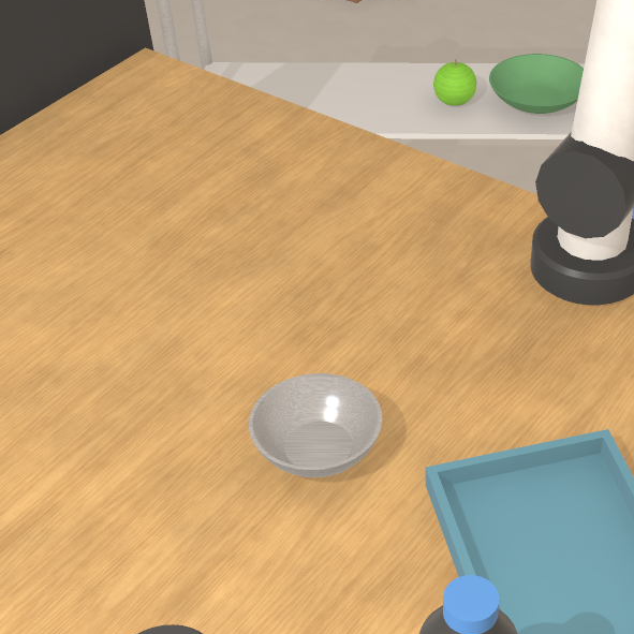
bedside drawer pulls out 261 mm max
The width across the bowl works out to 99 mm.
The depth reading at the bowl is 876 mm.
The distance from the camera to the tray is 784 mm.
